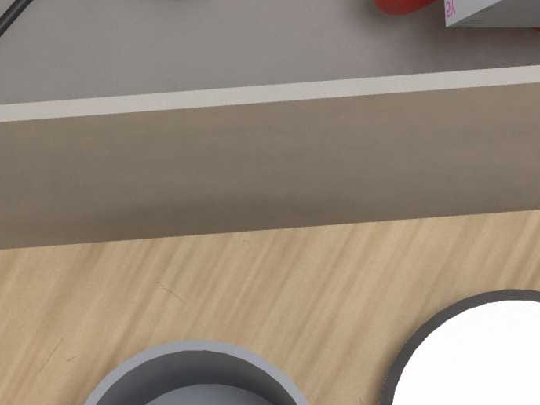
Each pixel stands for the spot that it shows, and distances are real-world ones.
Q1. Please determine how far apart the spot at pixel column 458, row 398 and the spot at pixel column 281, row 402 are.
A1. Somewhere around 5.4 cm.

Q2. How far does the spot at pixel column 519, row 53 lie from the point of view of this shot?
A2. 106.1 cm from the camera.

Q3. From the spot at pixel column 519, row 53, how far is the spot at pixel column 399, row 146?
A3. It's about 15.2 cm.

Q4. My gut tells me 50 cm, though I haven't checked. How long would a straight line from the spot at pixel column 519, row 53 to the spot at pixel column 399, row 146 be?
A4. That's roughly 15.2 cm.

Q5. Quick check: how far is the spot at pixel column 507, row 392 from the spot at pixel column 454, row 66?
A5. I'd say 11.3 cm.

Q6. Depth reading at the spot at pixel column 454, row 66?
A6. Roughly 106.1 cm.

